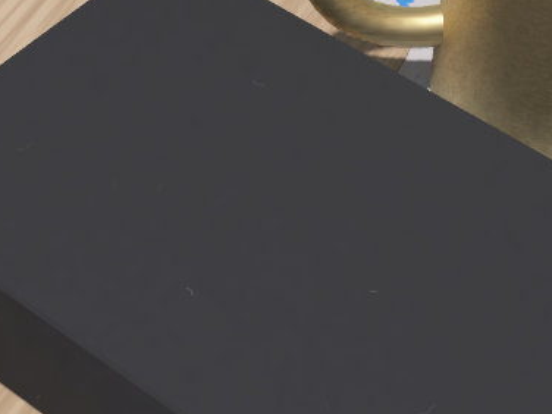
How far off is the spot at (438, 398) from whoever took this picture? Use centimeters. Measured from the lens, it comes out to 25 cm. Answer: 25 cm.
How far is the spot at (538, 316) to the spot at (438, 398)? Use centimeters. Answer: About 2.2 cm.
